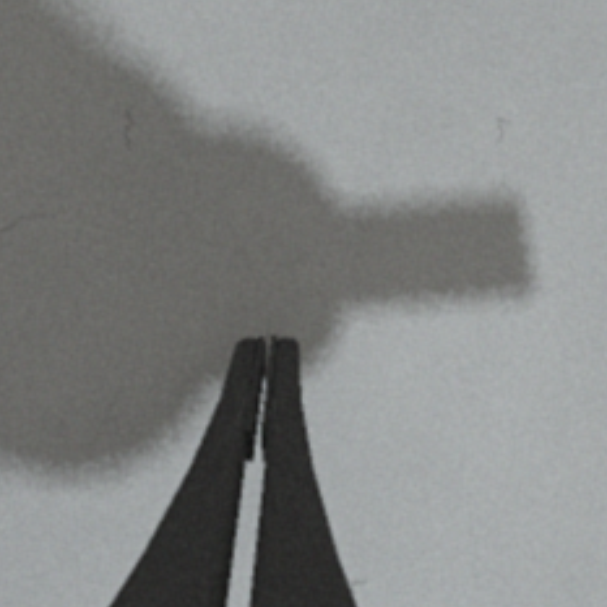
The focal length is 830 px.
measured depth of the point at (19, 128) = 13.4 centimetres
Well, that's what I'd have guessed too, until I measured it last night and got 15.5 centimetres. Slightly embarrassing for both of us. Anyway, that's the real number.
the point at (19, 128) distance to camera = 15.5 centimetres
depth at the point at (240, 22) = 15.8 centimetres
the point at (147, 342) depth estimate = 15.4 centimetres
